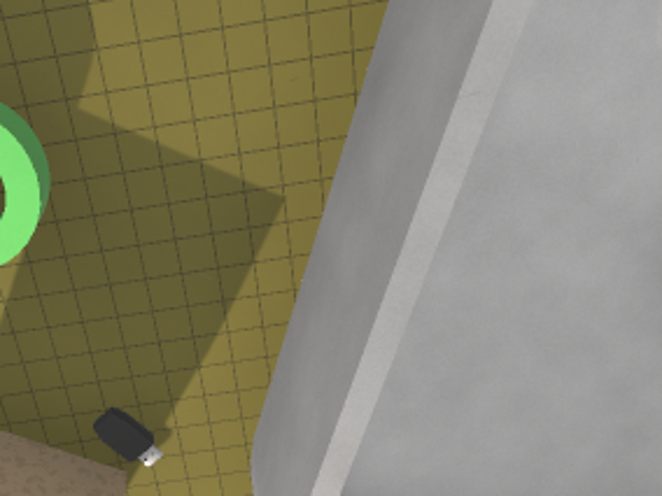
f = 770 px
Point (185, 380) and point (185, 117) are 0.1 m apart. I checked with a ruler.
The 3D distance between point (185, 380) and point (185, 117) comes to 0.1 m.
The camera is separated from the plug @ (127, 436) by 0.28 m.
